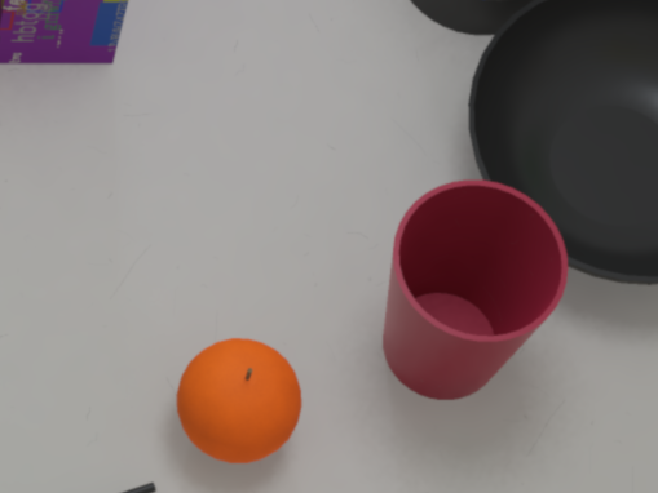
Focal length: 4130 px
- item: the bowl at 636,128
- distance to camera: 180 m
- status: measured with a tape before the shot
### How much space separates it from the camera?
180 m can't be right. It looks like about 2.17 m.

